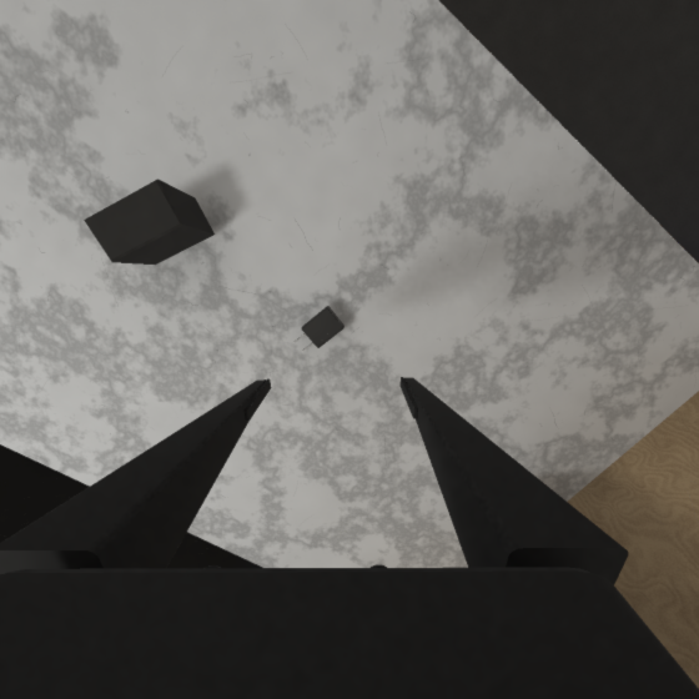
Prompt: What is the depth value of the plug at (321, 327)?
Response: about 0.255 m

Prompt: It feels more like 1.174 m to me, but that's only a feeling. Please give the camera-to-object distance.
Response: about 0.255 m

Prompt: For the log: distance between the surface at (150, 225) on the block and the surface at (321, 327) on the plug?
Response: about 0.159 m

